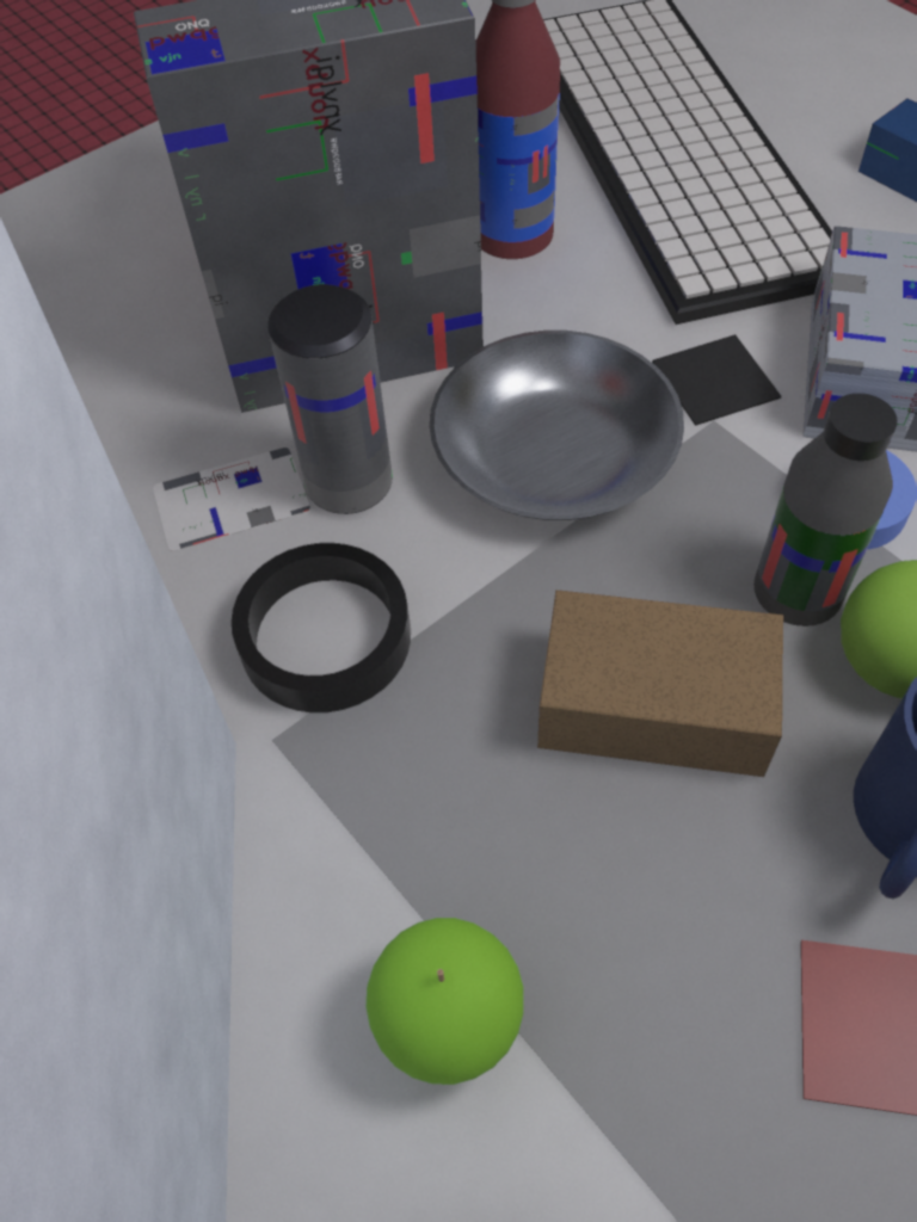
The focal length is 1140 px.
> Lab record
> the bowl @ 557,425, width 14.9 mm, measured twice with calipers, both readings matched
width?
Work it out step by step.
14.9 mm can't be right, so I'll go by the picture.
Depth ≈ 66.8 cm
Opposite edges: (429, 425), (683, 425)
Span in the image = 683 − 429 = 254 px
True span = depth × span in the image ÷ focal length = 66.8 × 254 ÷ 1140 = 14.9 cm
